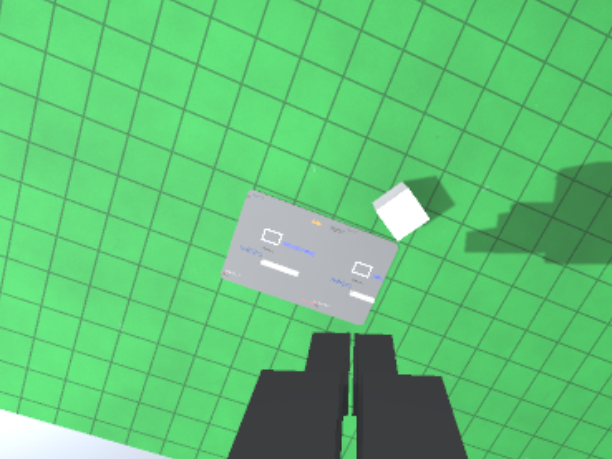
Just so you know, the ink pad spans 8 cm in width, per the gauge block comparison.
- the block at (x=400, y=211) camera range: 19.3 cm
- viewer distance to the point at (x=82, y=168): 21.8 cm
